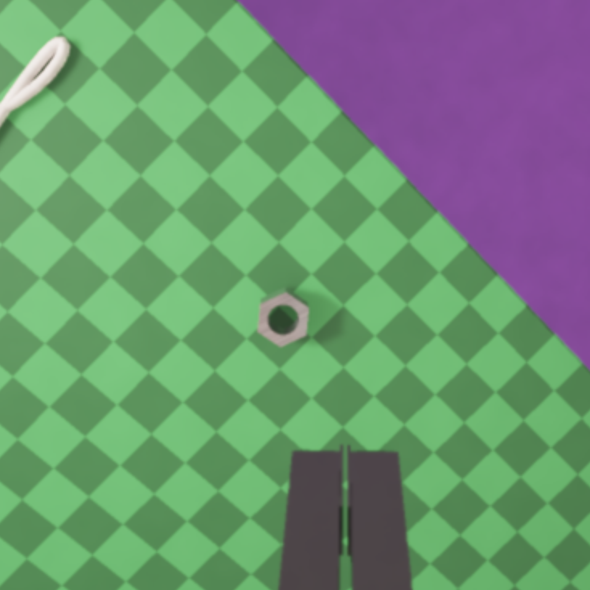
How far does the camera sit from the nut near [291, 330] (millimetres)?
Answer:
372 mm.
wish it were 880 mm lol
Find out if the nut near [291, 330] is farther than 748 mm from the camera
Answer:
Nope.
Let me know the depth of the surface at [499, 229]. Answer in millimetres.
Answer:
998 mm.
